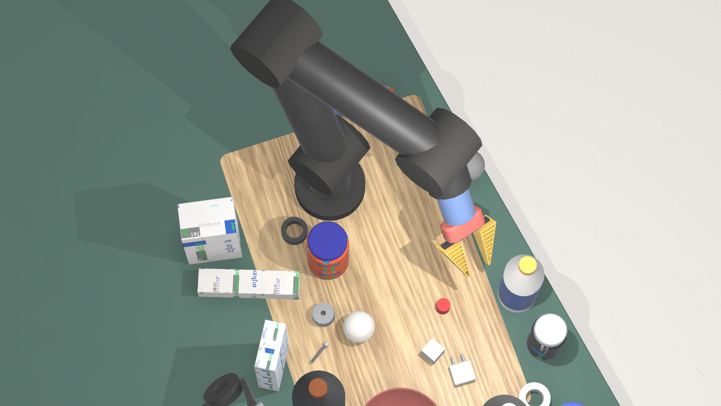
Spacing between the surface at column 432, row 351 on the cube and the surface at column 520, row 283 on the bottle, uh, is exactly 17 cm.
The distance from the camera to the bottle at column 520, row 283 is 244 cm.
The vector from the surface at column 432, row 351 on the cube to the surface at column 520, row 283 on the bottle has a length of 17 cm.
